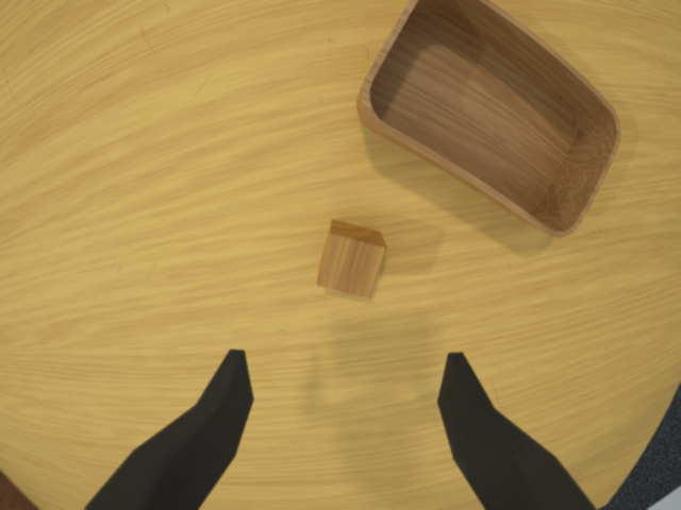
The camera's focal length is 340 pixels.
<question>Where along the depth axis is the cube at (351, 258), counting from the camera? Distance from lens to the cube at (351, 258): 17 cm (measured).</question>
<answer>17 cm</answer>
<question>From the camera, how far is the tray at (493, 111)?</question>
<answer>16.8 cm</answer>
